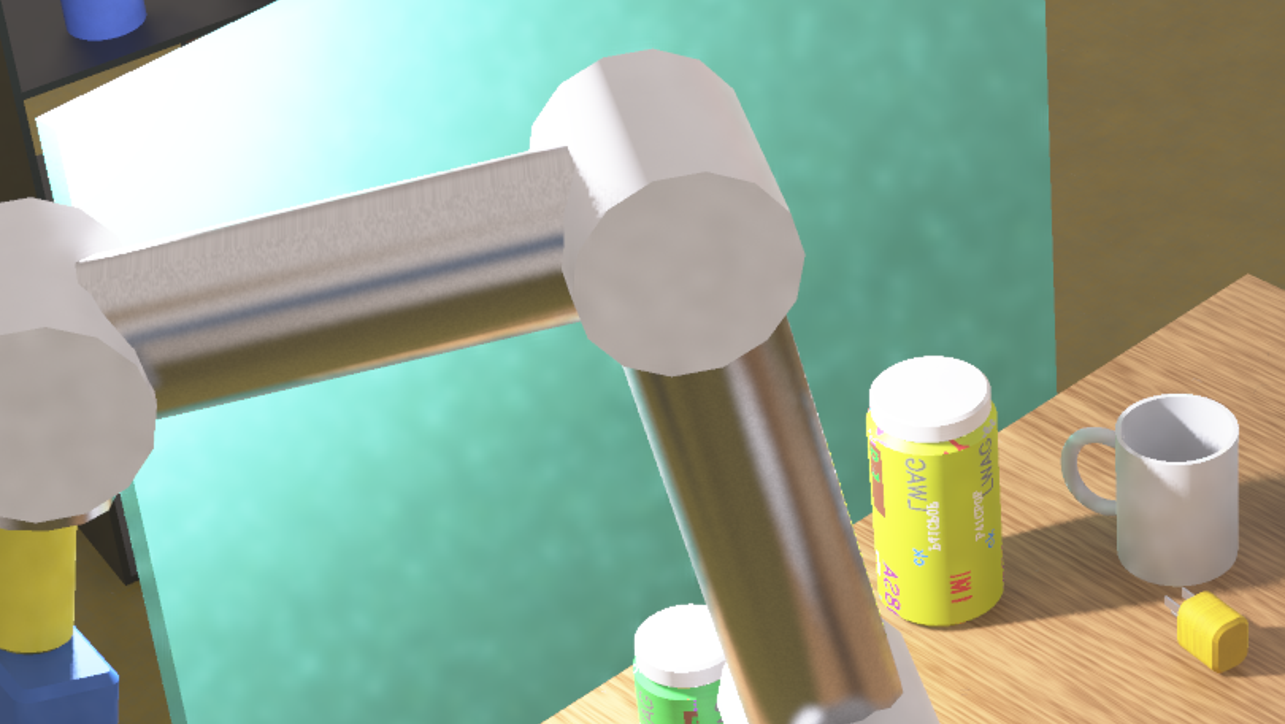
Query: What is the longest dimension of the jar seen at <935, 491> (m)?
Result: roughly 0.16 meters
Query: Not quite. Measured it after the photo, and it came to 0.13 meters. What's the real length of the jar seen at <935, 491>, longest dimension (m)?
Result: 0.13 meters
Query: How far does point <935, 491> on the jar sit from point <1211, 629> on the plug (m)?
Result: roughly 0.14 meters
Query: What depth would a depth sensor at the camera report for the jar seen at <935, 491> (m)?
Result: roughly 1.62 meters
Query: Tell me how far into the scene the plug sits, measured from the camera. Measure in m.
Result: roughly 1.61 meters
